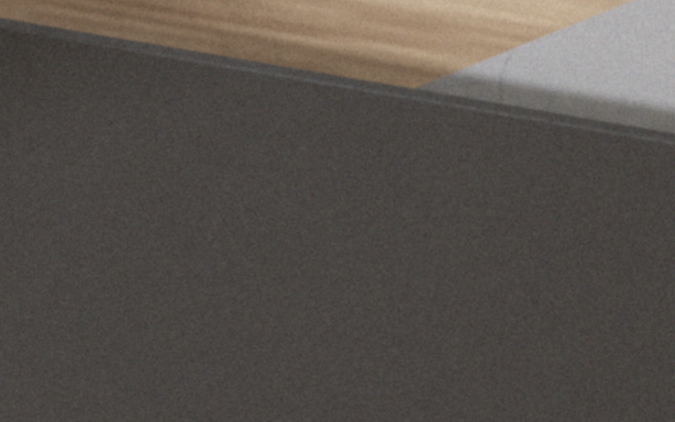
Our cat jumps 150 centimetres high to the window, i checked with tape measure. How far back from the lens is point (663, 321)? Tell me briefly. It's about 48 centimetres away.
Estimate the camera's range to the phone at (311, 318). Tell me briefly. Maybe 48 centimetres.
